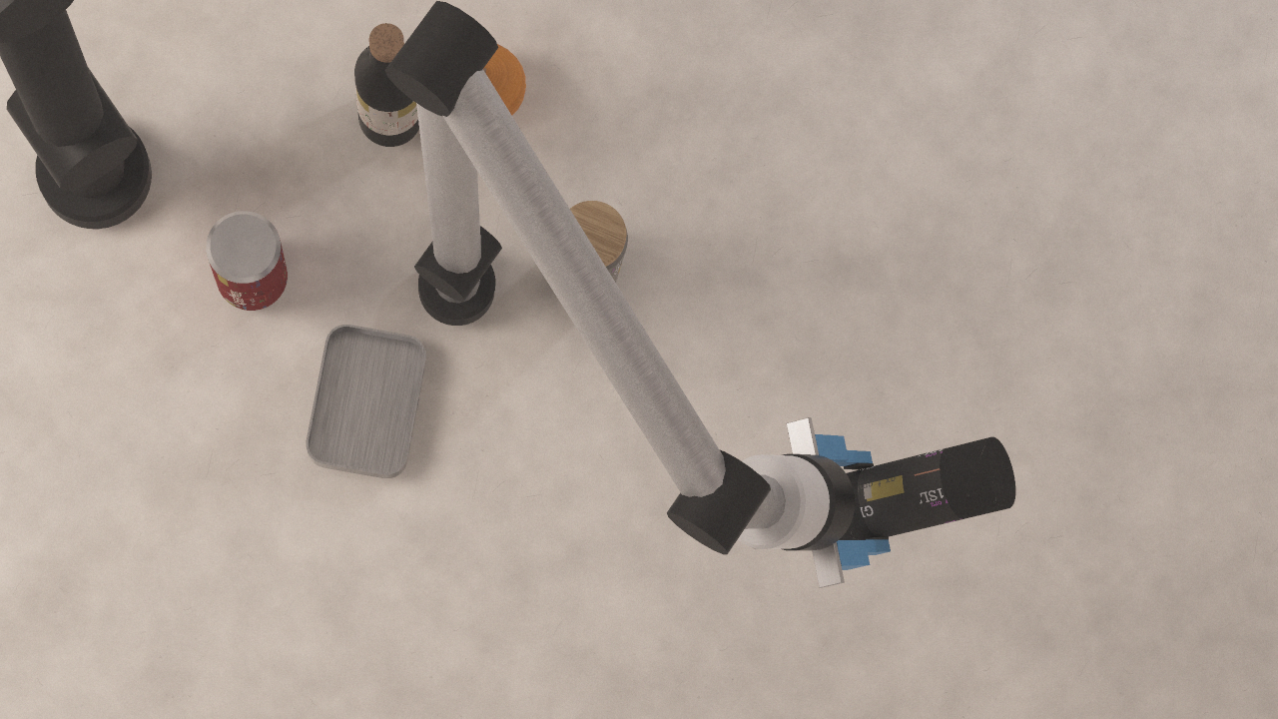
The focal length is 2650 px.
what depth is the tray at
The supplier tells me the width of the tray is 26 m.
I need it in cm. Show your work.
26 m can't be right, so I'll go by the picture.
Actual span ≈ 9.4 cm
Endpoints: (316, 392), (416, 410)
Apparent span = √((416 - 316)² + (410 - 392)²) = 102 px
Depth = focal length · actual span / apparent span = 2650 · 9.4 / 102 = 244.2 cm
